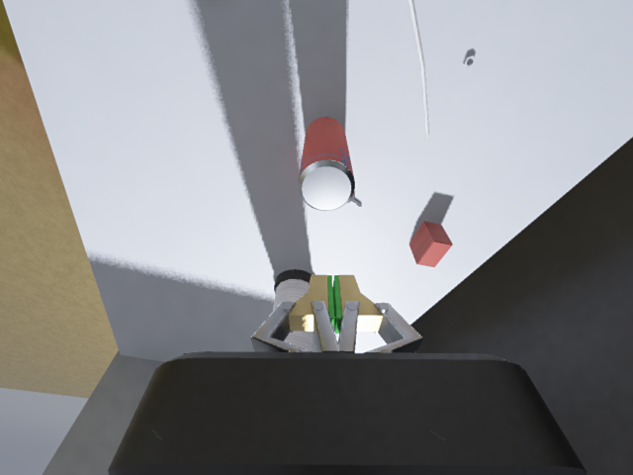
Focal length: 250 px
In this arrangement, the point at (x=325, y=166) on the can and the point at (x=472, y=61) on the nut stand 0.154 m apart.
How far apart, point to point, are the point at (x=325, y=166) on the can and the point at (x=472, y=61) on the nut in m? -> Going straight from the point at (x=325, y=166) on the can to the point at (x=472, y=61) on the nut covers 0.154 m.
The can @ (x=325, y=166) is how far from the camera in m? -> The distance from the camera to the can @ (x=325, y=166) is 0.155 m.
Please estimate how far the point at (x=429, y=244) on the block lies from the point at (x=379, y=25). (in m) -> The point at (x=429, y=244) on the block and the point at (x=379, y=25) are 0.205 m apart.
